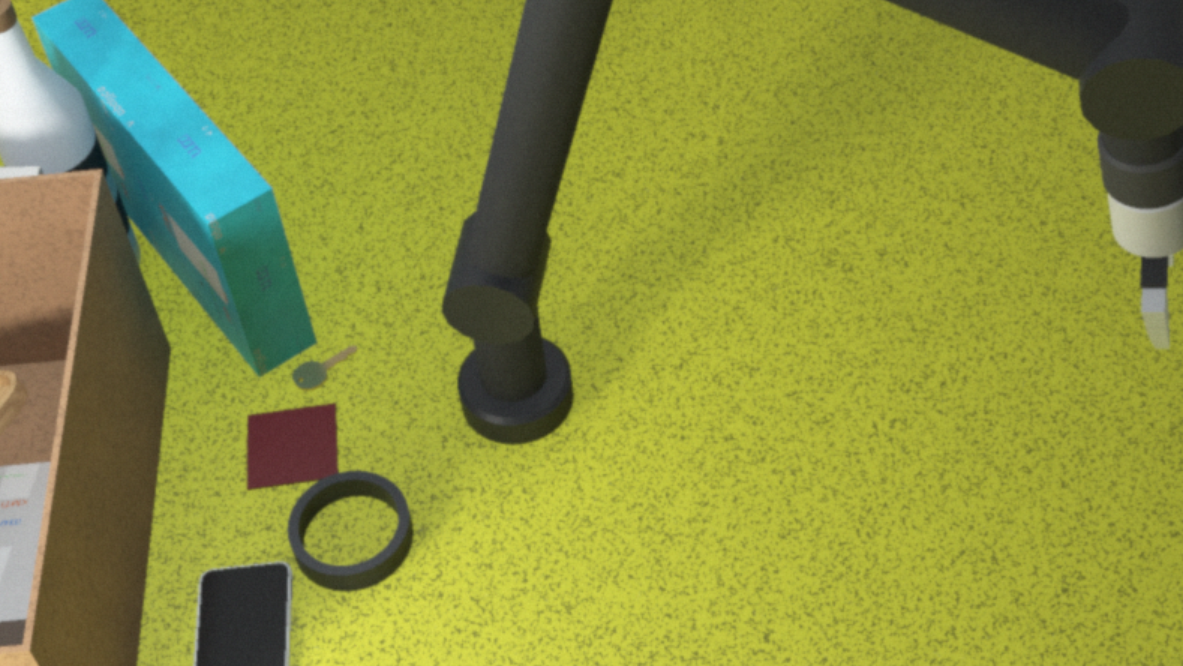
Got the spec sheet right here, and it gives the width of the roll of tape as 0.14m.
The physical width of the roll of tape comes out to 0.14m.
